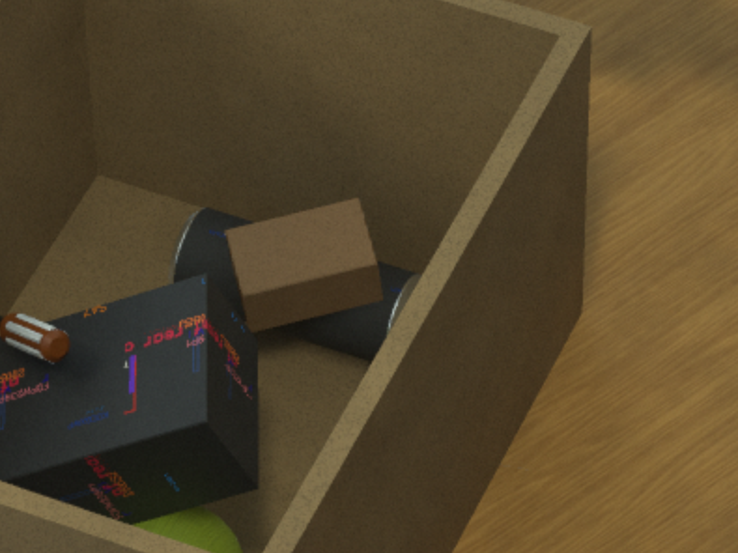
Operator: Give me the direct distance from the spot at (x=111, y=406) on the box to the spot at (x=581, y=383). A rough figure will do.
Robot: 31 cm.
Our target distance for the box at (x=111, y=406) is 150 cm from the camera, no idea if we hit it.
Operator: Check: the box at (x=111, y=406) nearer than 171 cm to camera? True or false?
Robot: False.
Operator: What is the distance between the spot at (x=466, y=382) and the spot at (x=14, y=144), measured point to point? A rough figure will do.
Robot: 29 cm.
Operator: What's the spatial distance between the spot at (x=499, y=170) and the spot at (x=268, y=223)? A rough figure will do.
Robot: 20 cm.
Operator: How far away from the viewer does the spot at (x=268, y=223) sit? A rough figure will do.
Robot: 245 cm.
